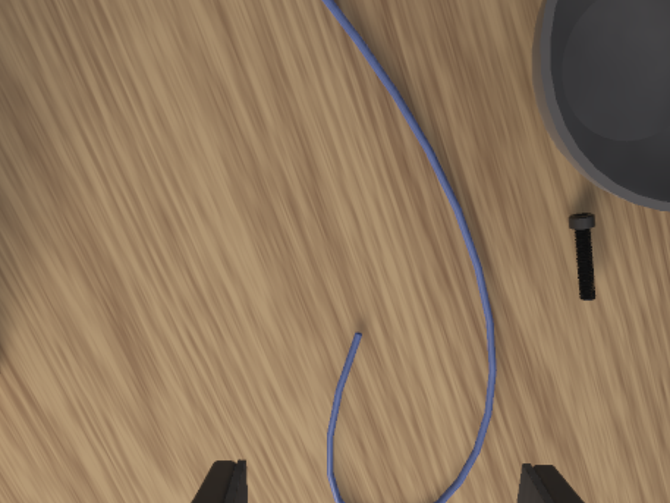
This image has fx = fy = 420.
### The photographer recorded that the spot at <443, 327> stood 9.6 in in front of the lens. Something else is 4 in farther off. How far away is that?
13.6 in.

